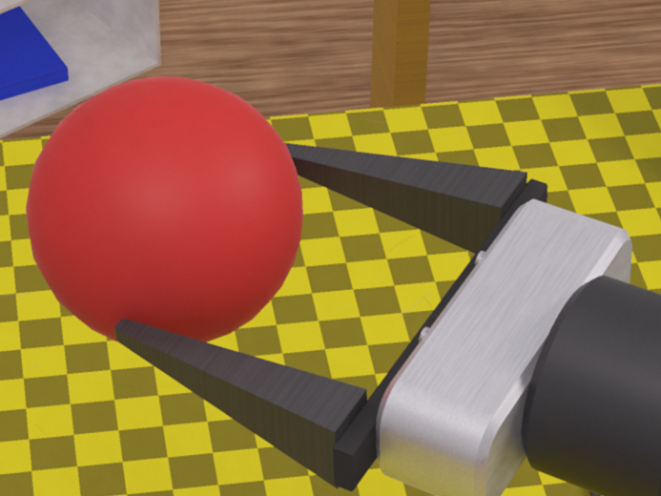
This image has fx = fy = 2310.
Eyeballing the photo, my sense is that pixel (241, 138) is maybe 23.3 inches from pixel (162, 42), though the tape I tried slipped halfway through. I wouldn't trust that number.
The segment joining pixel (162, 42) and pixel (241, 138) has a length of 88.3 inches.
